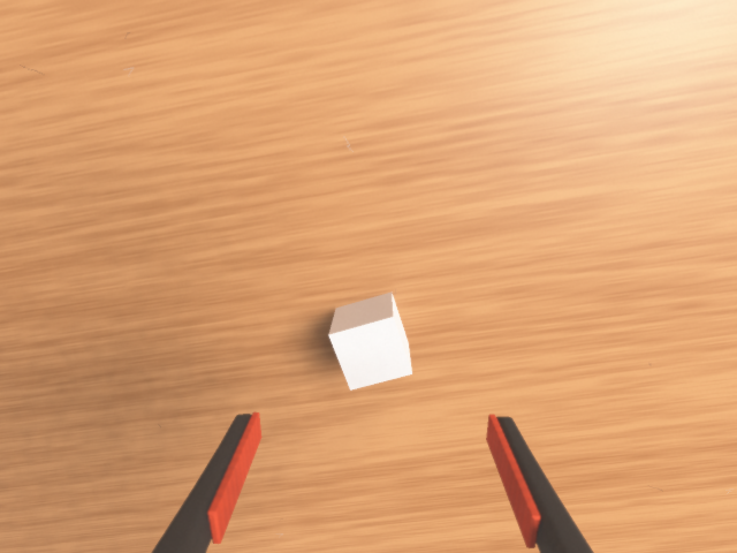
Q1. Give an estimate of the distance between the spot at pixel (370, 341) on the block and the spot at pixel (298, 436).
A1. ~7.7cm.

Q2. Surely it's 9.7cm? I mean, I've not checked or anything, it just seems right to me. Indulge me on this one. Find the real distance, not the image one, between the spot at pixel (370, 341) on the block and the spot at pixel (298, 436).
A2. ~7.7cm.

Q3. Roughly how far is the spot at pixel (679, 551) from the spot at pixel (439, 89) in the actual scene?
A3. ~25.6cm.

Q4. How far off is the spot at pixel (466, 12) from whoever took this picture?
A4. ~13.4cm.

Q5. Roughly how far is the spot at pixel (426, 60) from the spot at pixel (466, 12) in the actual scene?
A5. ~1.9cm.

